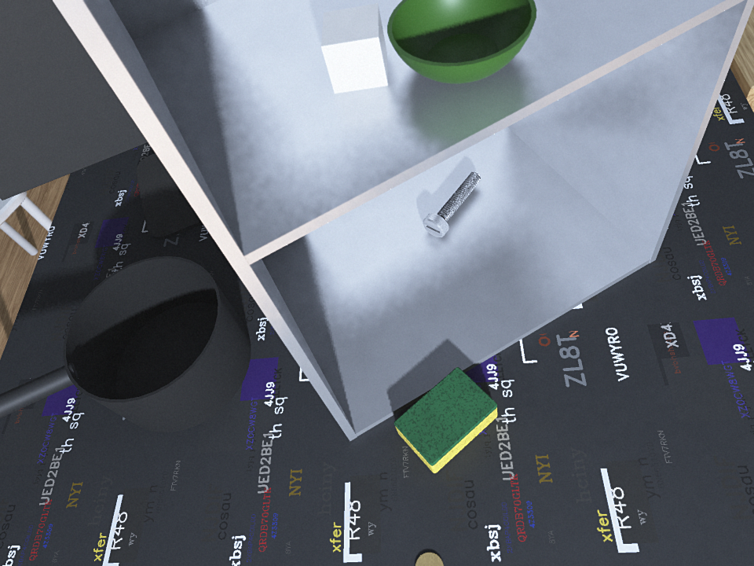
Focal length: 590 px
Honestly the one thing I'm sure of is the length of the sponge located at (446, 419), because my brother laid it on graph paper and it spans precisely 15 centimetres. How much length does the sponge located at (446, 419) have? 15 centimetres.
